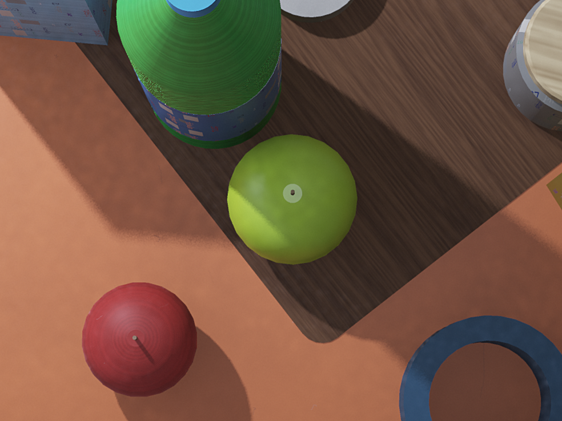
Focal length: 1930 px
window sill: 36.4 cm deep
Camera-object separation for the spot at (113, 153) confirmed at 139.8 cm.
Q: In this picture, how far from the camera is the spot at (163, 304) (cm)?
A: 132.5
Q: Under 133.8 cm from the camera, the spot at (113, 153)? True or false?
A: false
